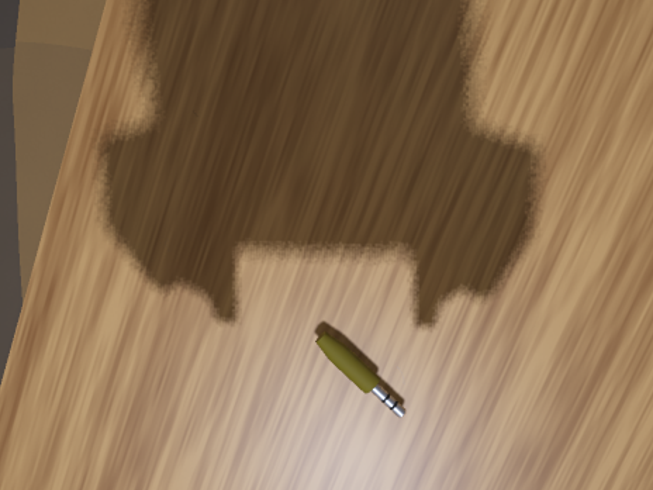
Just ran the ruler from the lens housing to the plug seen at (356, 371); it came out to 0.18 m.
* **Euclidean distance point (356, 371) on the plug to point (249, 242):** 0.043 m
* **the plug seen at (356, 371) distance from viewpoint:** 0.18 m
